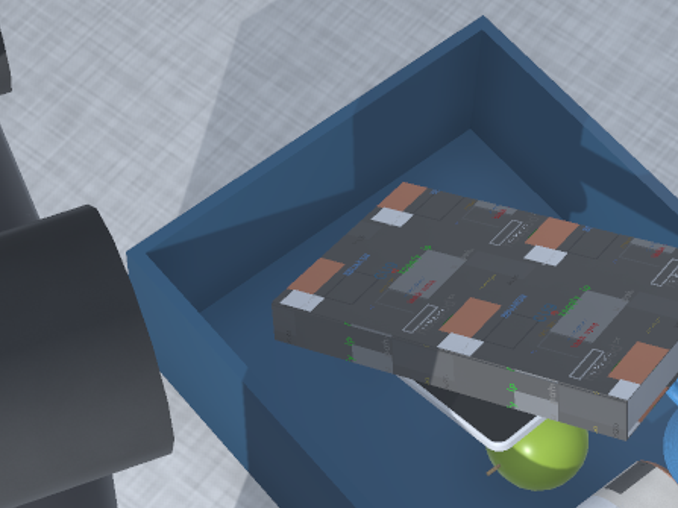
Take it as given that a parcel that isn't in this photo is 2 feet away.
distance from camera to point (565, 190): 5.3 feet.
